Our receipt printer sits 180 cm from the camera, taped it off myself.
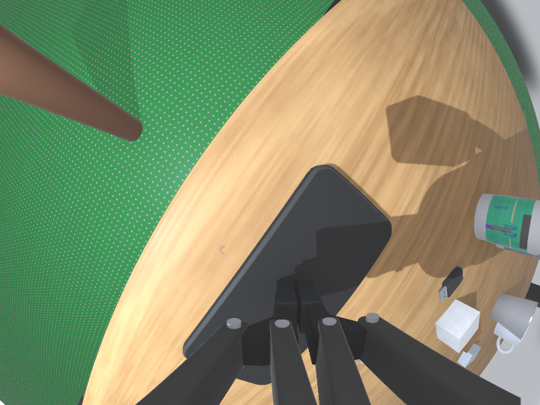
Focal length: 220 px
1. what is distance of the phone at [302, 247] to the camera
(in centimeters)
11.1
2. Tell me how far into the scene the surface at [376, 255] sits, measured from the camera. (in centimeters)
12.2
